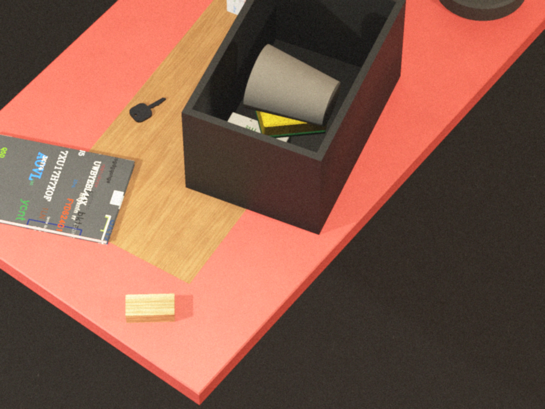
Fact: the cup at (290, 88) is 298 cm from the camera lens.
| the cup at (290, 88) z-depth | 298 cm |
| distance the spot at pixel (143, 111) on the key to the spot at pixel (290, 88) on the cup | 29 cm |
